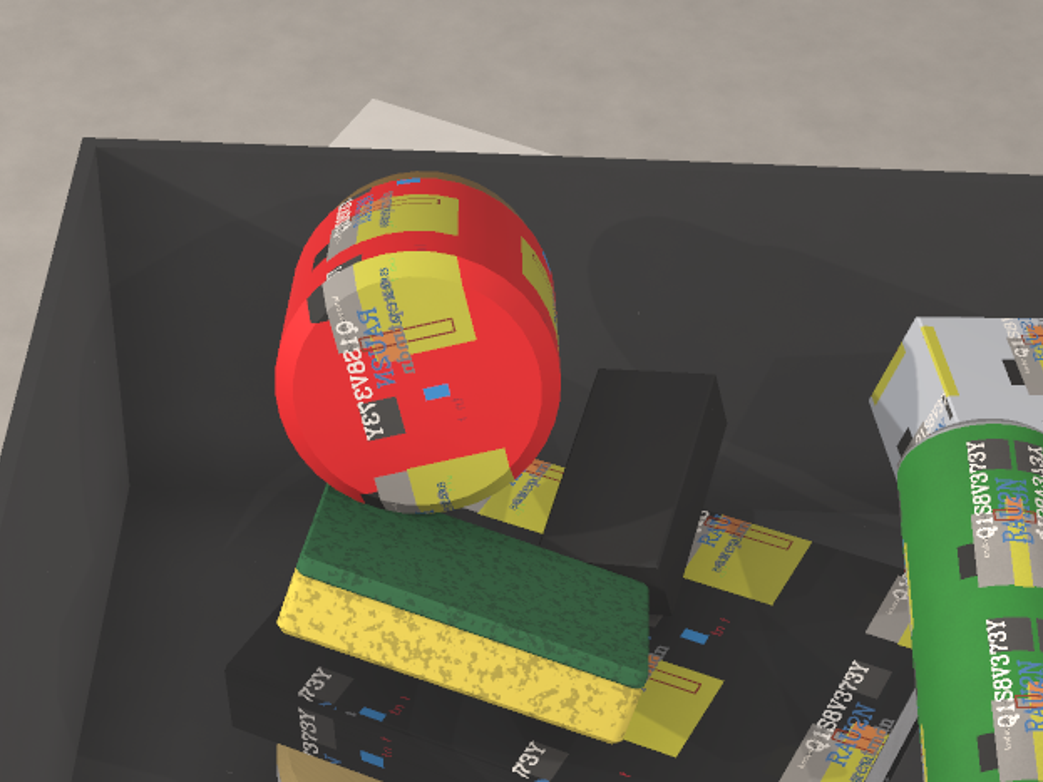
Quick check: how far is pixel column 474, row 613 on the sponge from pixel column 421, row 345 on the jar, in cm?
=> Around 8.4 cm, point to point.
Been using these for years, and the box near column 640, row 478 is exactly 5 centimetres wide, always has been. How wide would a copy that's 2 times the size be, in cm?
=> Going by the figure you gave, it's 10 cm.
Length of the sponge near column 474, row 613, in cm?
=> 11.5 cm.
